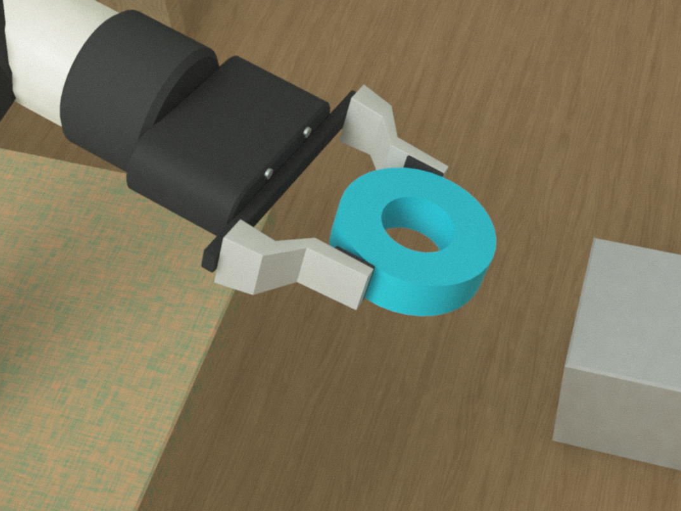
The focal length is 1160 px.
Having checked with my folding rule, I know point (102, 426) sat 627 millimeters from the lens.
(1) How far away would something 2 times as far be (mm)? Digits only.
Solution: 1254
